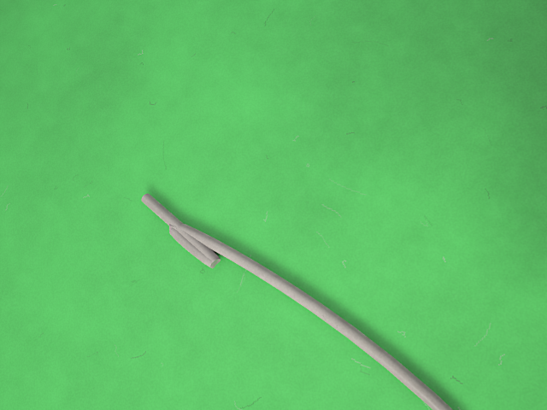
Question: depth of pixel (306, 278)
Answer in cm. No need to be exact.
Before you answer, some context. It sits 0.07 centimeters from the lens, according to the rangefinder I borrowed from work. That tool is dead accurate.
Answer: It looks closer to 18 centimeters, so I'd double-check that 0.07 centimeters.

